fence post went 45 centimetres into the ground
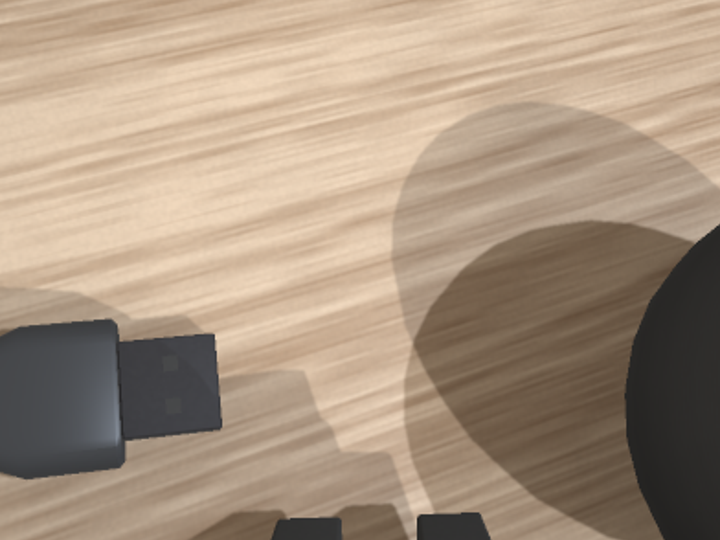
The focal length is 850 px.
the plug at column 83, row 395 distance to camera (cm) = 10
